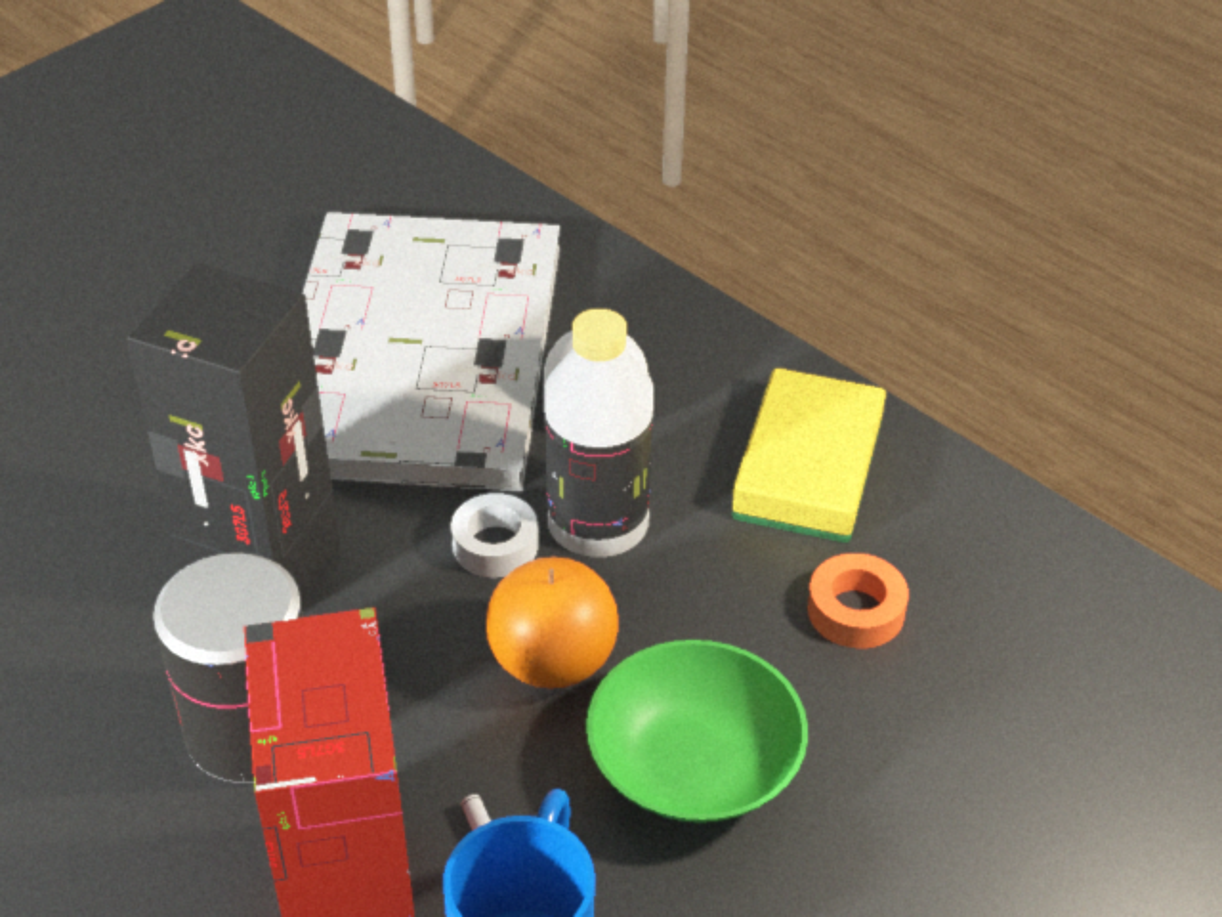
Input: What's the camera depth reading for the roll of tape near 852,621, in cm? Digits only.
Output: 106.5
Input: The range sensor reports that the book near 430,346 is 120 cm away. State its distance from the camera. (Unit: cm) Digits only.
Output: 120
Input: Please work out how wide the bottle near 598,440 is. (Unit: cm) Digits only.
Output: 5.8
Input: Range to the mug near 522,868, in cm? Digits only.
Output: 89.9
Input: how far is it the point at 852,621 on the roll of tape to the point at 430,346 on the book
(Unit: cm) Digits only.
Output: 34
